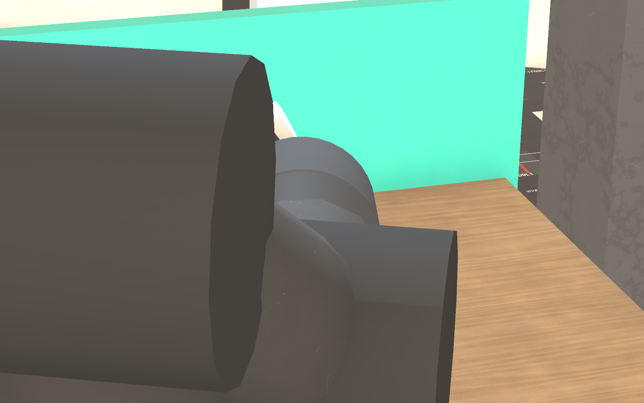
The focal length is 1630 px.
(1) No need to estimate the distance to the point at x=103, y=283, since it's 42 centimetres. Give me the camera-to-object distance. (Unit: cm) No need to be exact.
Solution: The stated value is 42 centimetres.
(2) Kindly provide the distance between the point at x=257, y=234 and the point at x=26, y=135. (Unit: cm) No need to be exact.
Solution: I get 9 centimetres.
